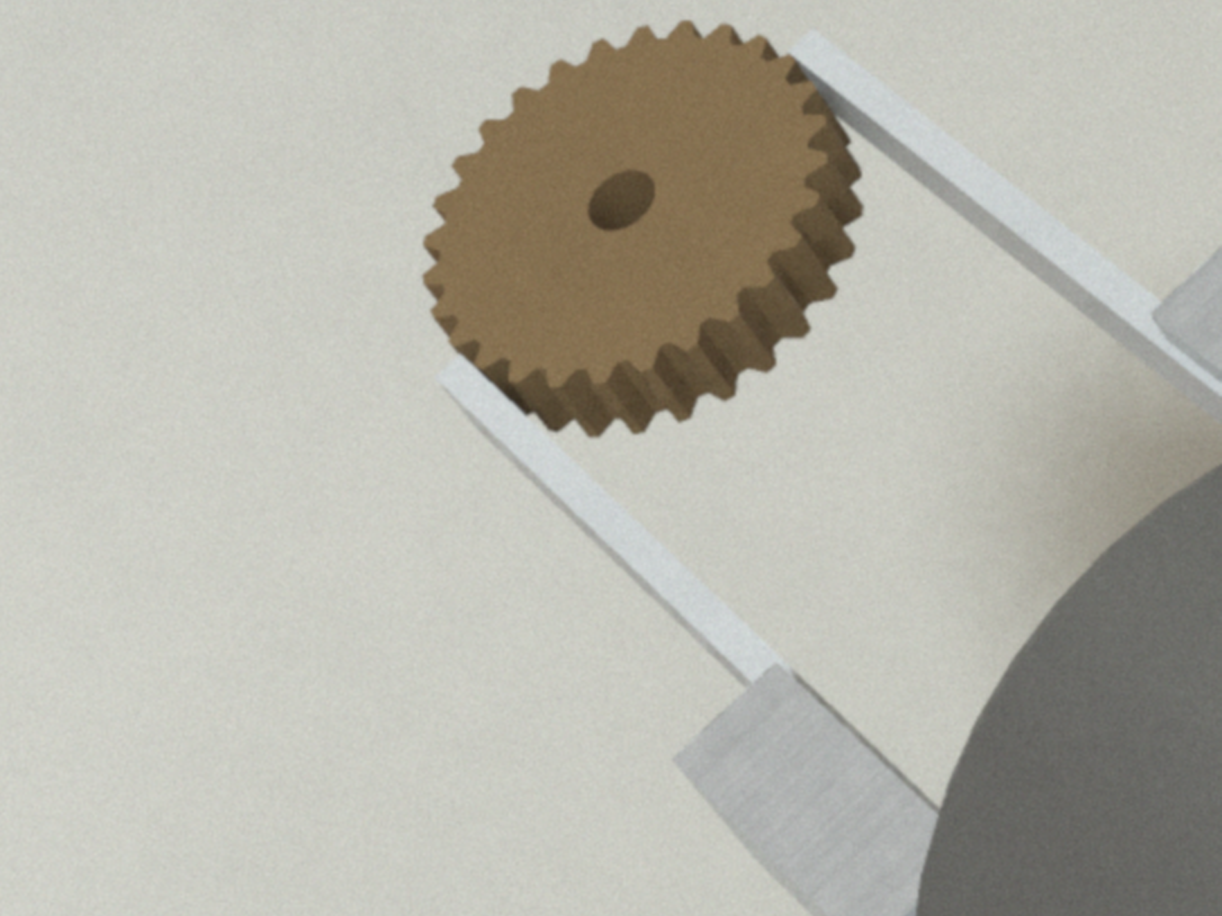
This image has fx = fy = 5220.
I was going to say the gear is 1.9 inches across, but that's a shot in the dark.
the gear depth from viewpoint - 21.4 inches
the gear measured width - 1.8 inches
